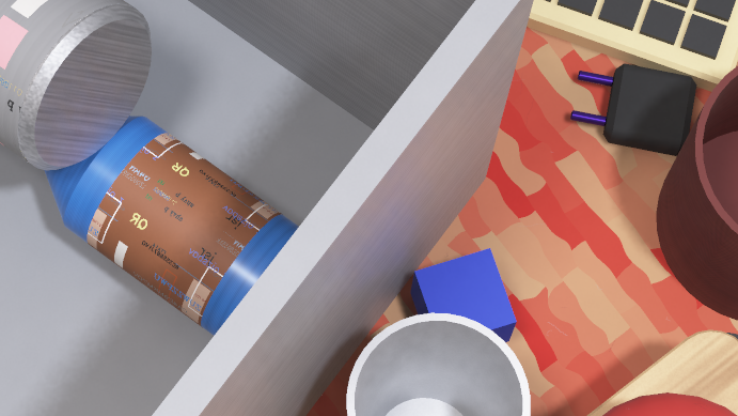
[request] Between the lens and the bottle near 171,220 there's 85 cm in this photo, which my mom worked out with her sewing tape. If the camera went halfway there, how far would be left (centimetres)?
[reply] 42.5 cm.
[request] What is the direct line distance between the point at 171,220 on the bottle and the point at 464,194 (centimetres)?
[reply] 12.7 cm.
